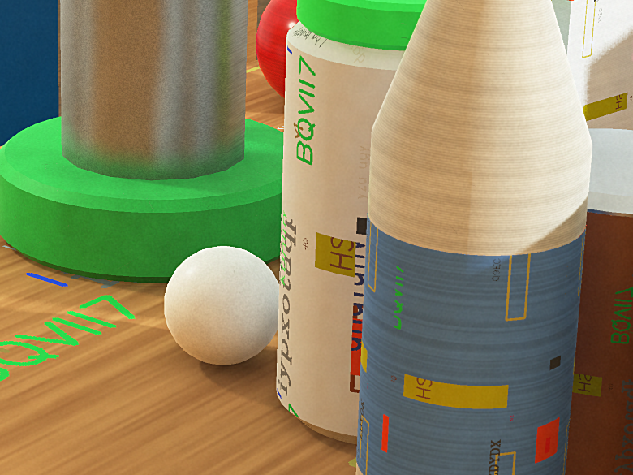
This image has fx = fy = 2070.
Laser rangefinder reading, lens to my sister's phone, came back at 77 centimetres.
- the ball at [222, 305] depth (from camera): 72.8 centimetres
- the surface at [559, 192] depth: 54.3 centimetres
